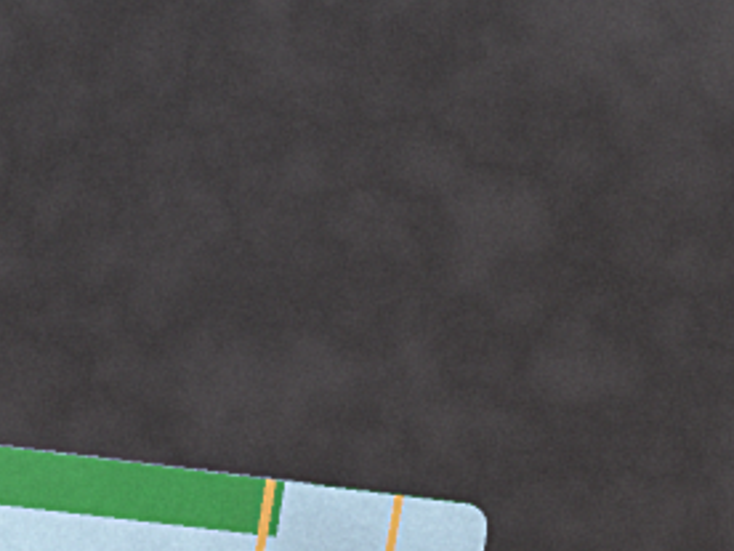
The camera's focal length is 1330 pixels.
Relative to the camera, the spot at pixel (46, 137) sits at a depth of 15.4cm.
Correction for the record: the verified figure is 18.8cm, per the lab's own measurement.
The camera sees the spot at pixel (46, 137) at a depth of 18.8cm.
